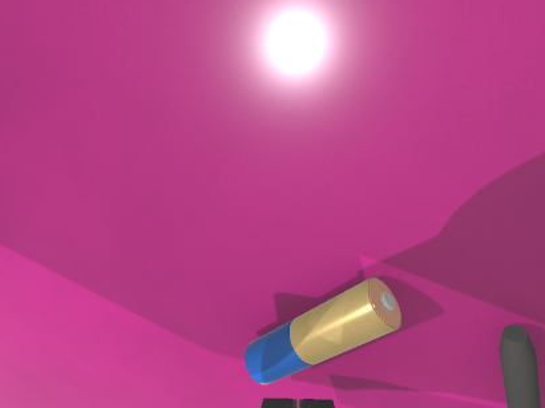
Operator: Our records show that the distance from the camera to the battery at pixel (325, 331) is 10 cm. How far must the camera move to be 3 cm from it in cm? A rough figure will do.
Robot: 7 cm.
